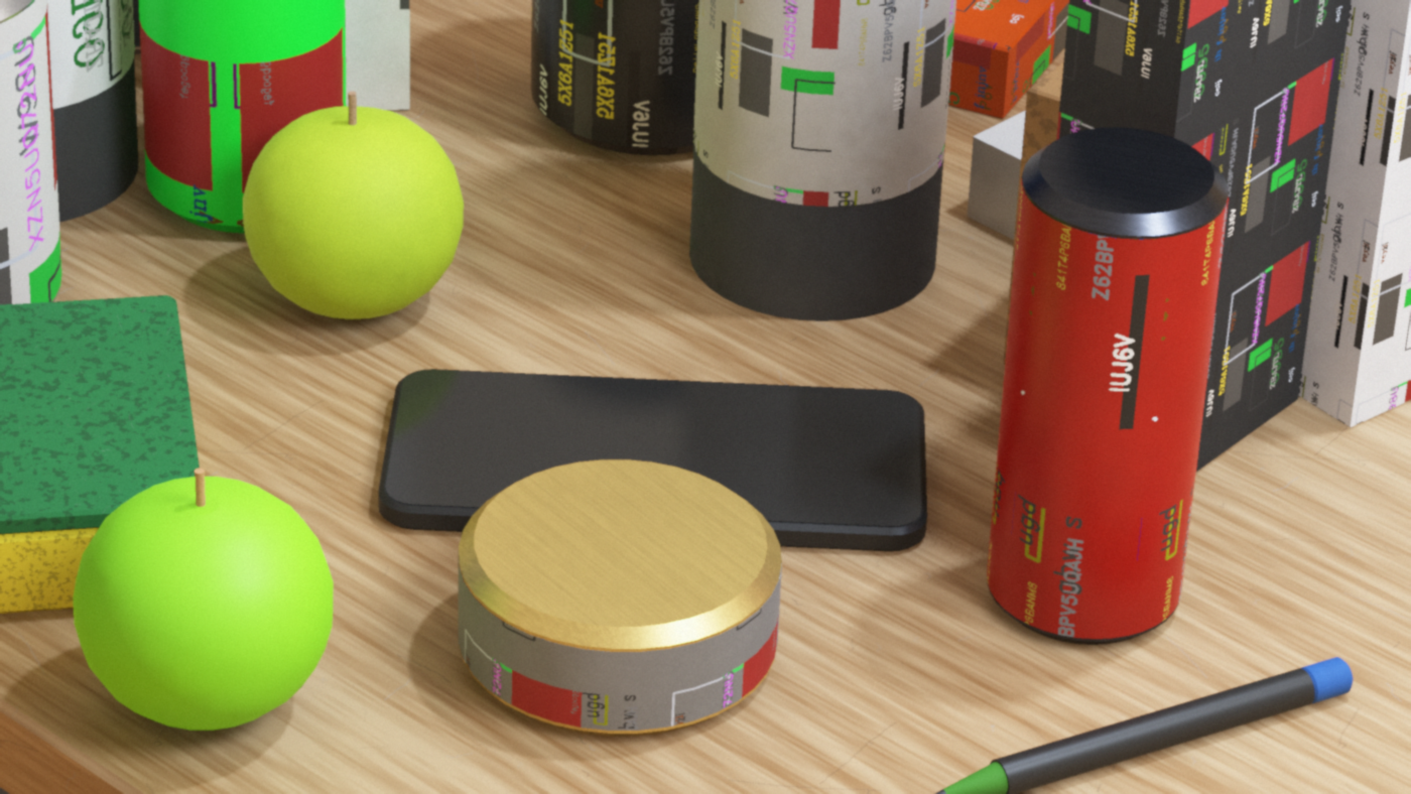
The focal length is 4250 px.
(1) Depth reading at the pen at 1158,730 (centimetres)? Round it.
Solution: 110 centimetres
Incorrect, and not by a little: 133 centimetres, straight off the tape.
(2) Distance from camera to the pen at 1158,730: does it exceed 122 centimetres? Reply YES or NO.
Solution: YES
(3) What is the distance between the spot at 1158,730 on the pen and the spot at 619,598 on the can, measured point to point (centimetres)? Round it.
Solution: 17 centimetres
